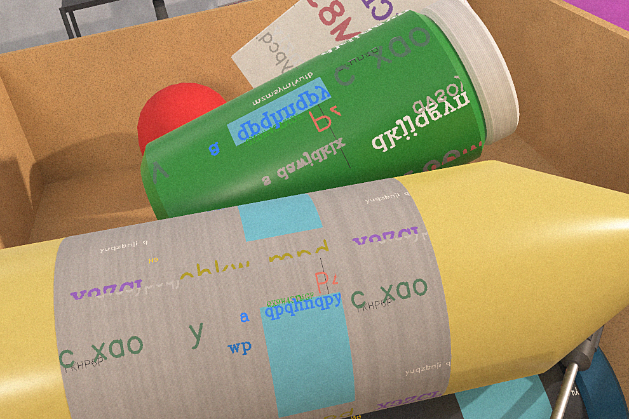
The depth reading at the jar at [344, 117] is 268 mm.
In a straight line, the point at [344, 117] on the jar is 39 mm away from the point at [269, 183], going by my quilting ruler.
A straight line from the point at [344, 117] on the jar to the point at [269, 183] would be 39 mm long.
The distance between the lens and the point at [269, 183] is 268 mm.
